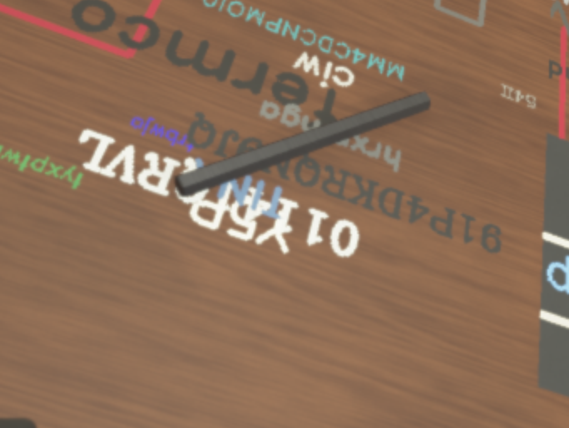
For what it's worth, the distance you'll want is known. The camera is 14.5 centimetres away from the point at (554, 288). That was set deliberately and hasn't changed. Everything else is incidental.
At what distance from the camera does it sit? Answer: 14.5 centimetres
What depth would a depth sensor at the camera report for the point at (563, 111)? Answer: about 17 centimetres
